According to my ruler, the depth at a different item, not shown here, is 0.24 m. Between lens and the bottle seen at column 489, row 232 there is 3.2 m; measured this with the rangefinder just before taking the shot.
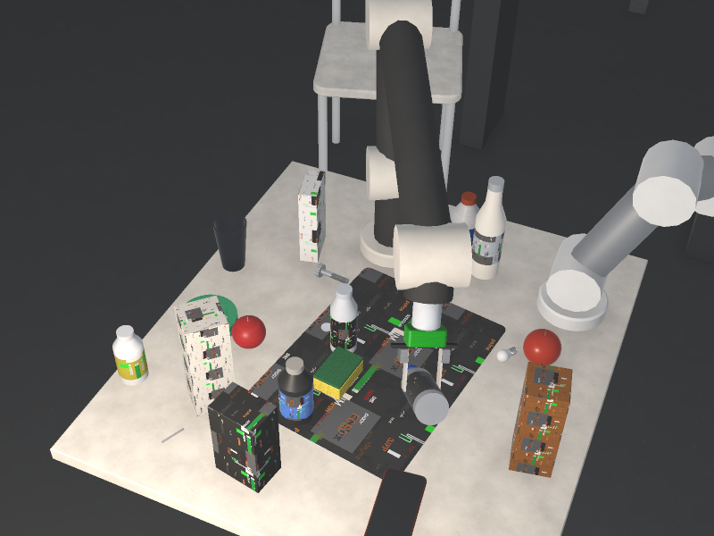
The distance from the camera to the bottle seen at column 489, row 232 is 3.2 m.
